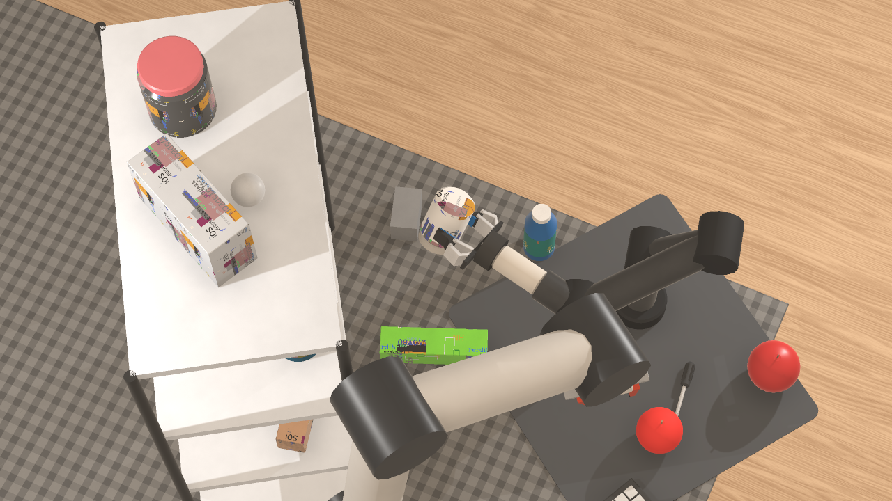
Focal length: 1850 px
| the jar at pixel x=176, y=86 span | 0.13 metres |
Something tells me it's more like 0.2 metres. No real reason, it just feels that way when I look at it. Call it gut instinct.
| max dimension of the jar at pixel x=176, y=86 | 0.13 metres |
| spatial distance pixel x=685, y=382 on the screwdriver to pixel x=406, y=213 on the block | 0.53 metres |
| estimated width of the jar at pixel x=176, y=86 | 0.09 metres |
